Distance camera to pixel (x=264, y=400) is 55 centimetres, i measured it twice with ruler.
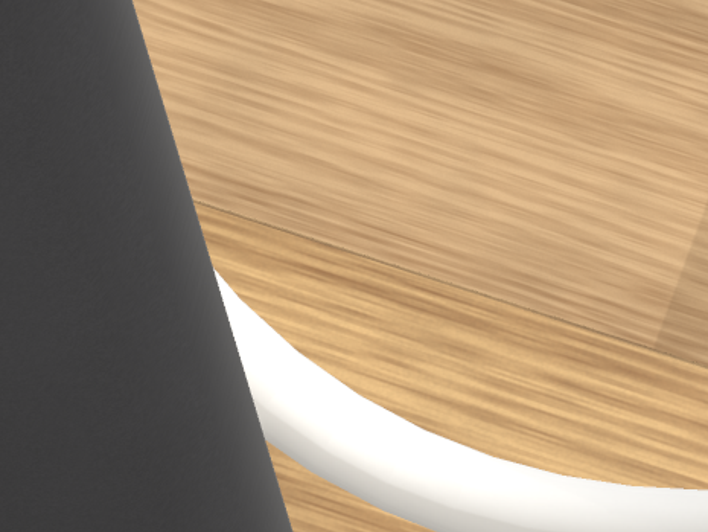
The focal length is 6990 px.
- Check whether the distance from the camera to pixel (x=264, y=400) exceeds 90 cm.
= No
